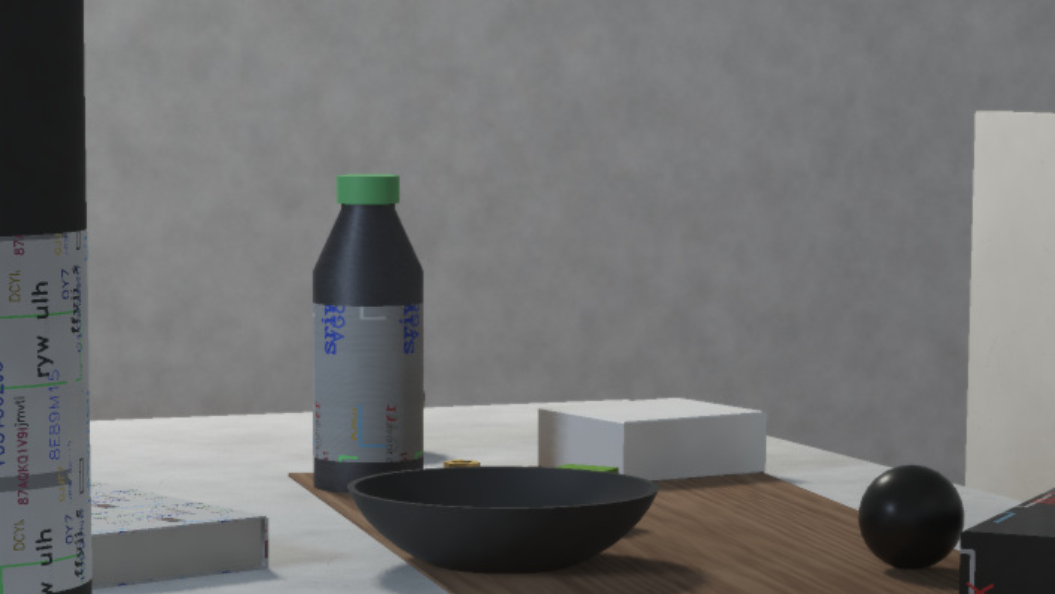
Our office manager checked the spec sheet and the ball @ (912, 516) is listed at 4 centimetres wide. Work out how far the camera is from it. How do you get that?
Physical size = 4.0 cm (your figure)
Endpoints: (859, 517), (964, 517)
Size in the image = 964 - 859 = 105 px
Focal length ≈ 3240 px
Distance from the camera = focal length · physical size / size in the image = 3240 · 4.0 / 105 = 123.4 cm
